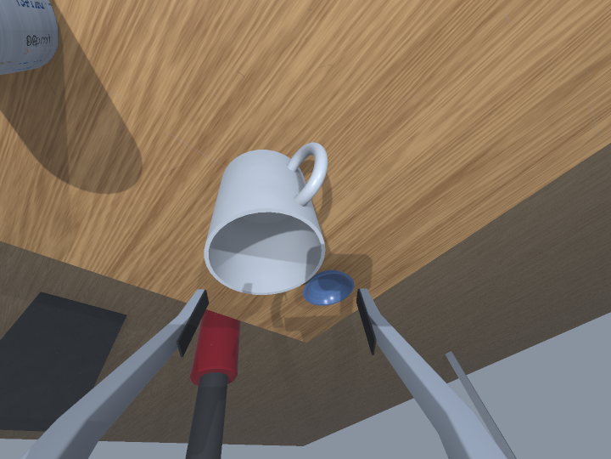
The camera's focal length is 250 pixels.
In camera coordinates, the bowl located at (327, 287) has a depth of 15 inches.
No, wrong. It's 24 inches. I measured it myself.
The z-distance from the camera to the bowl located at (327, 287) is 24 inches.
